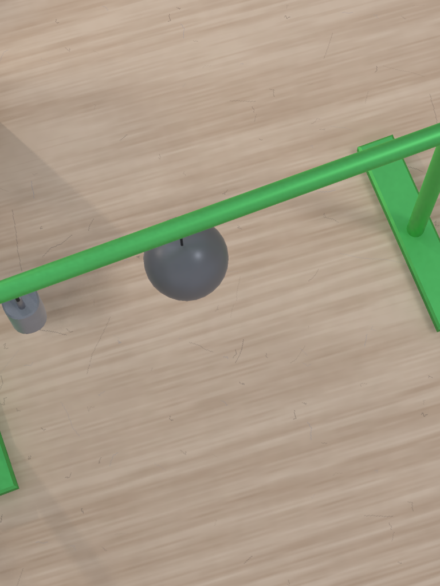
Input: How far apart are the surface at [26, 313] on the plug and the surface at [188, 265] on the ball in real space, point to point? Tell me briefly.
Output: Roughly 109 mm.
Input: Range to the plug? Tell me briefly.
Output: Roughly 836 mm.
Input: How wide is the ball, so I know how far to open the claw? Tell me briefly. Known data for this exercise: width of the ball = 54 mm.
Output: 54 mm wide.
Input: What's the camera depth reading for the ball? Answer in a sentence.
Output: The camera is 840 mm from the ball.
